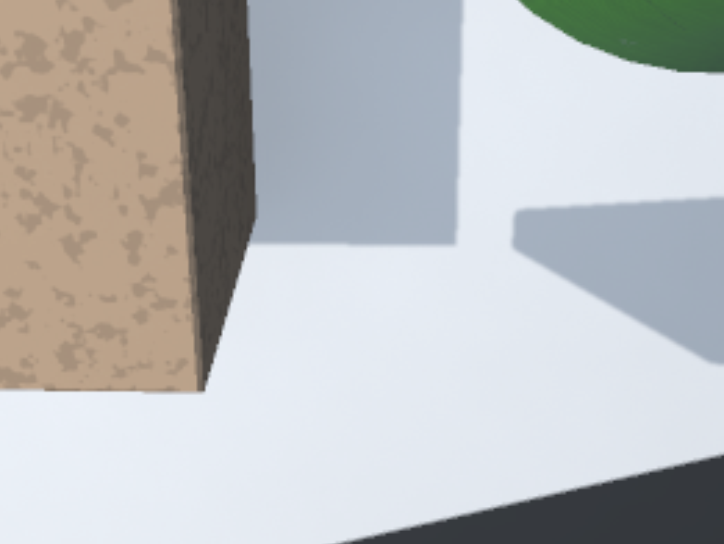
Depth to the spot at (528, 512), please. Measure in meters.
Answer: roughly 1.109 metres
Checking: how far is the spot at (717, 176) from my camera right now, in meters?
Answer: roughly 0.236 metres
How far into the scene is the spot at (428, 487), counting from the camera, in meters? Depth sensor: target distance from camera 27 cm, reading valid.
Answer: 0.27 metres
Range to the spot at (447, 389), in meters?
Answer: roughly 0.26 metres
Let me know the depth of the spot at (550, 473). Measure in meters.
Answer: roughly 0.267 metres
